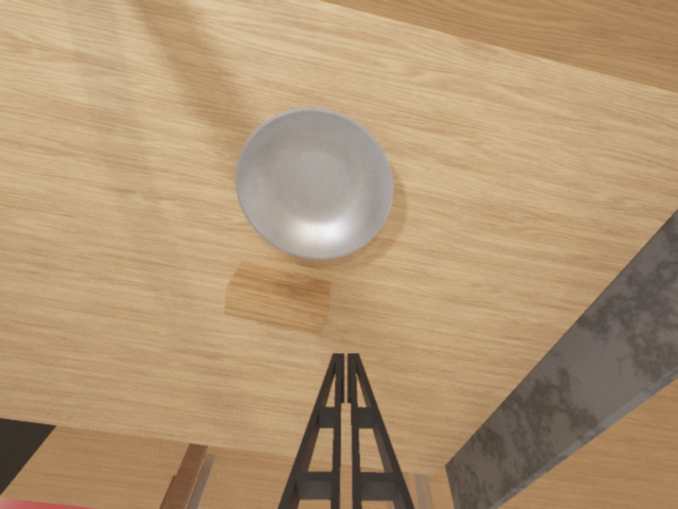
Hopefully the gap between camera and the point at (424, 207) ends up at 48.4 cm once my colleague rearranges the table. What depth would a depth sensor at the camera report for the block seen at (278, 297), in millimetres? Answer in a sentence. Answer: The block seen at (278, 297) sits 396 mm from the camera.
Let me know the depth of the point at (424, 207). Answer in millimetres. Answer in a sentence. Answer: The point at (424, 207) sits 381 mm from the camera.
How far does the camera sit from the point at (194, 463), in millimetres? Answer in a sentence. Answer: Measured from the camera, the point at (194, 463) is 2206 mm away.
